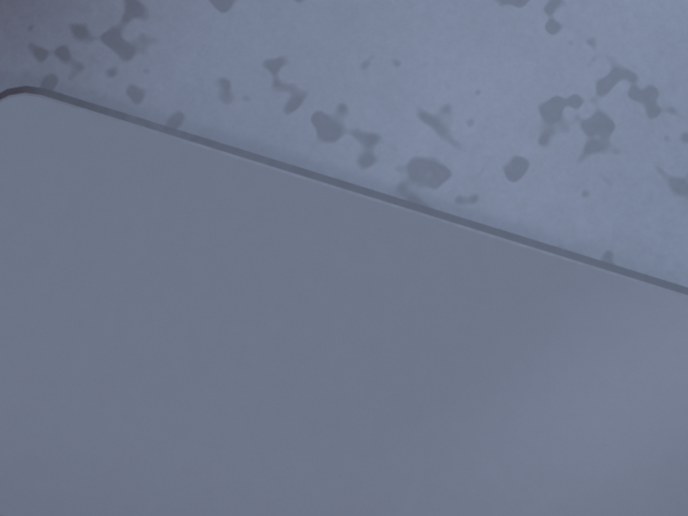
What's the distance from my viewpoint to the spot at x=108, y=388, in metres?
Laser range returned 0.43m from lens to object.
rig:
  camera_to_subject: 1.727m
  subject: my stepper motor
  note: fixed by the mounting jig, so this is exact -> 0.43m.
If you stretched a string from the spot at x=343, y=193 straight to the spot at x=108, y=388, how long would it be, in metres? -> Roughly 0.052m.
